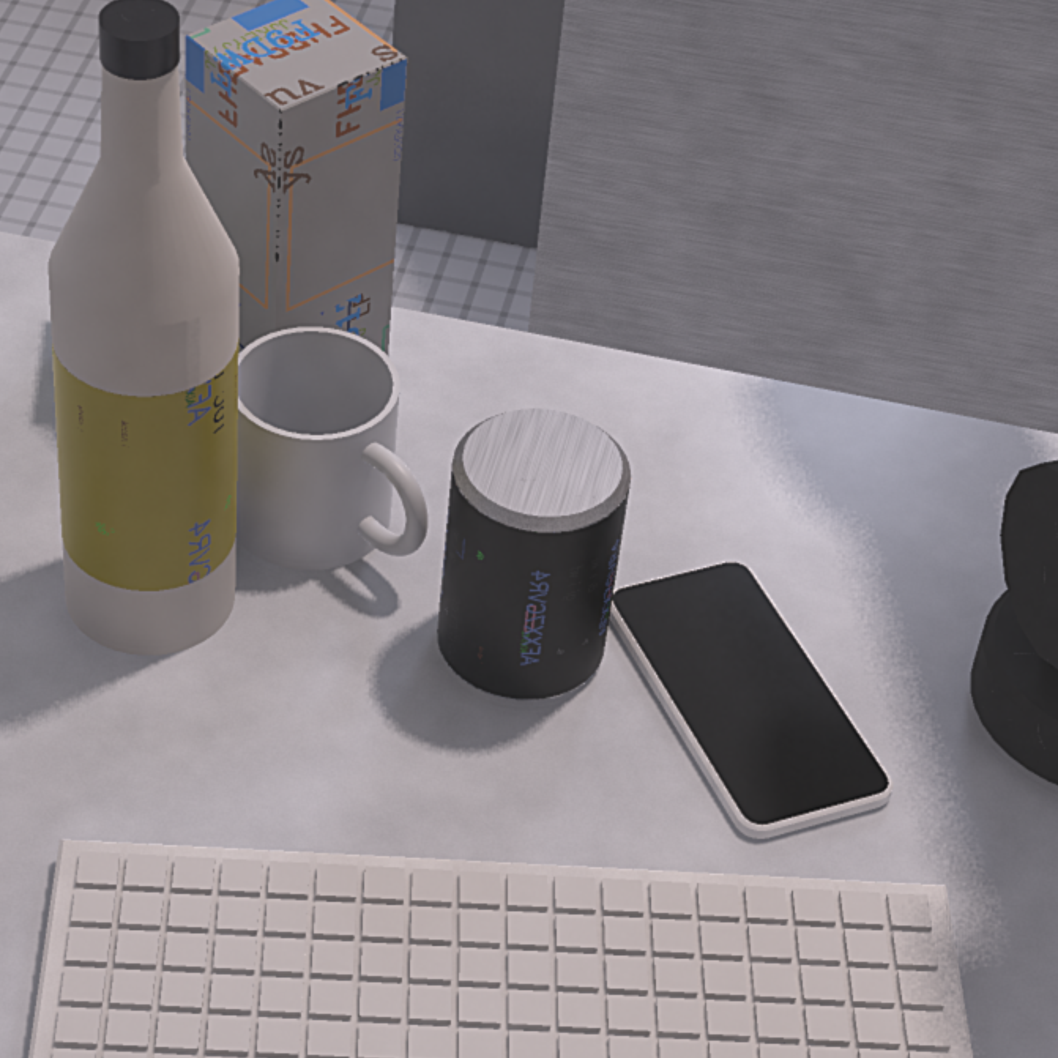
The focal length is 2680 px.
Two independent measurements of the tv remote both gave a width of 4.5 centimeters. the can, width 7.2 centimeters
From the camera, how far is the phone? 115.2 centimeters
